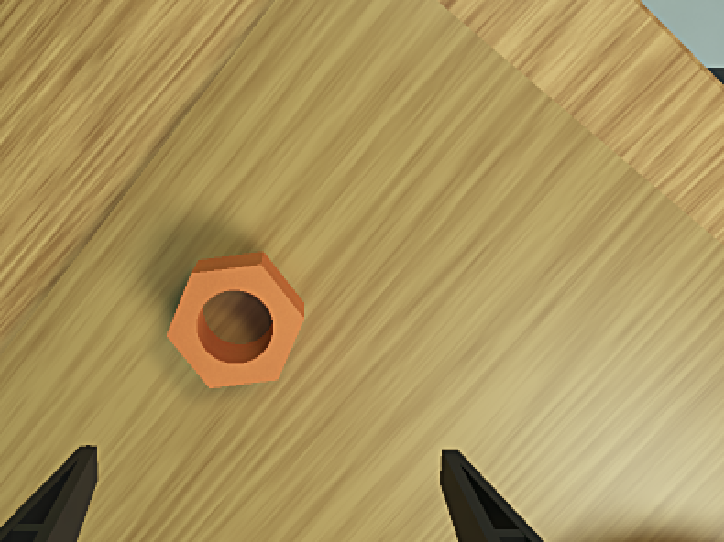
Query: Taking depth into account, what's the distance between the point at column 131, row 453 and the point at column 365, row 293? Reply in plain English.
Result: About 10.1cm, straight-line.
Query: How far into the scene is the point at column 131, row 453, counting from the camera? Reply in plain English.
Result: Estimated at 30cm.
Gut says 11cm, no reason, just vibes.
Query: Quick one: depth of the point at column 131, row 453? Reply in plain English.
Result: Somewhere near 30cm.
